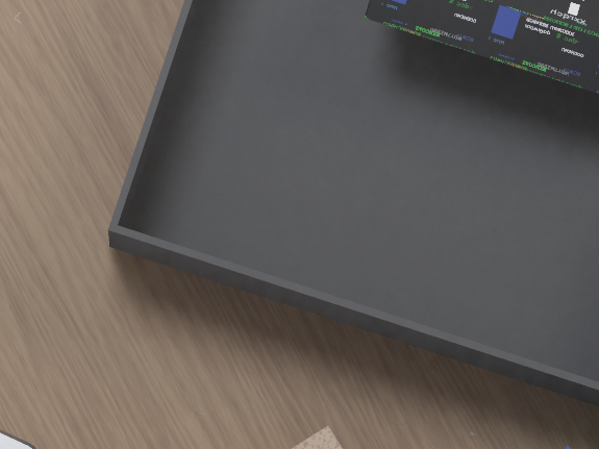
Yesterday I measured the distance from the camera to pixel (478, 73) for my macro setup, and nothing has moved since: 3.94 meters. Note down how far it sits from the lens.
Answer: 3.94 meters
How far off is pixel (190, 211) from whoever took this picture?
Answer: 3.92 meters
